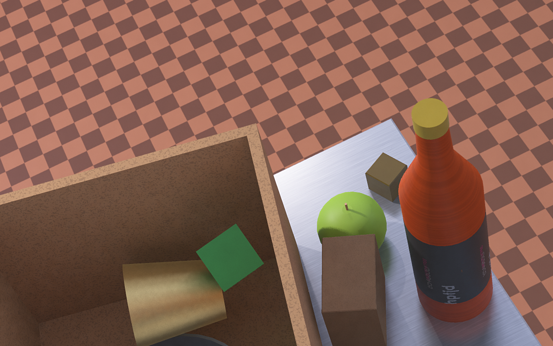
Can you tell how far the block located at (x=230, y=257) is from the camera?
1164 millimeters
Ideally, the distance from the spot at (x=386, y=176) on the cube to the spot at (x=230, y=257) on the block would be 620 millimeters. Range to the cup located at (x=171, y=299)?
1195 millimeters
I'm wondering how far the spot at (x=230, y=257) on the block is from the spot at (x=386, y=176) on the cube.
238 millimeters
